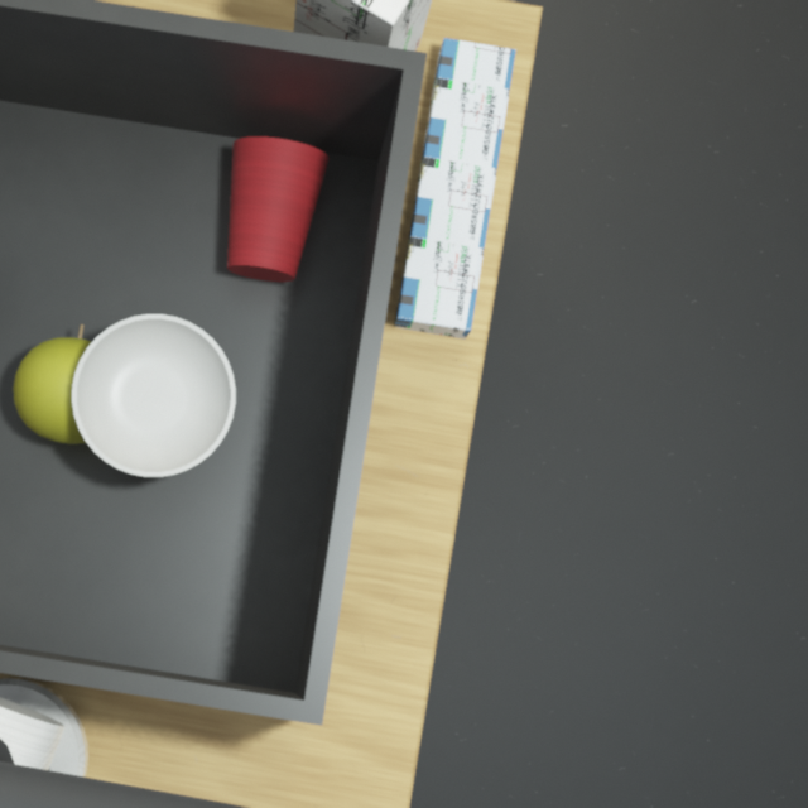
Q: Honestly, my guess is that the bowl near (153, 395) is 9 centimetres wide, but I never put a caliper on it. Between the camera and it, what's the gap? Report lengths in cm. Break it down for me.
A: Real span ≈ 10.5 cm
Endpoints: (72, 395), (234, 395)
Span in pixels = 234 - 72 = 162 px
Focal length ≈ 1950 px
Distance from the camera = focal length · real span / span in pixels = 1950 · 10.5 / 162 = 126.4 cm
